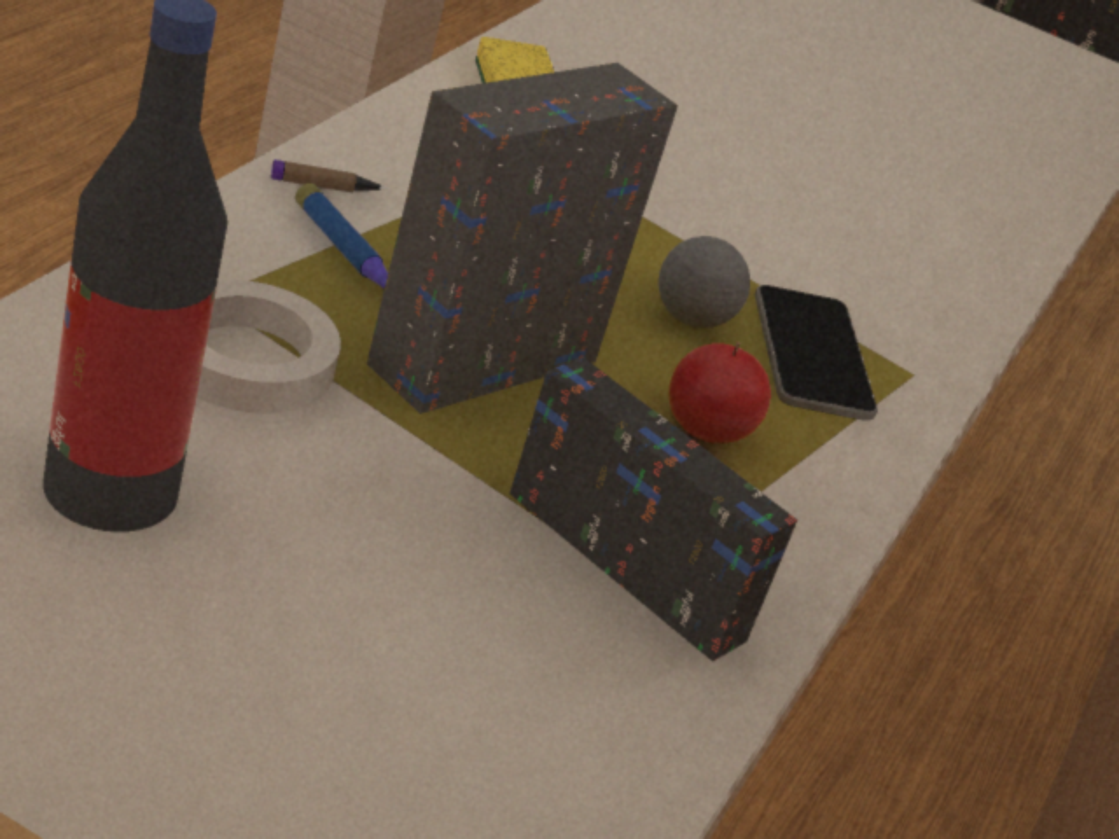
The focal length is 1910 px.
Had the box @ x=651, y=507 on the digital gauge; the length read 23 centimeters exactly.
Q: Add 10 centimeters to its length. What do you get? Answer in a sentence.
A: It works out to 33 centimeters.
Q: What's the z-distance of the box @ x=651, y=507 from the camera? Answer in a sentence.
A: The distance between the lens and the box @ x=651, y=507 is 143.5 centimeters.
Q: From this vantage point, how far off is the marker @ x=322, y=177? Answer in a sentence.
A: In camera coordinates, the marker @ x=322, y=177 has a depth of 184.8 centimeters.
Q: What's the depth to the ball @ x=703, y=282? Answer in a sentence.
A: The scene depth at the ball @ x=703, y=282 is 176.9 centimeters.
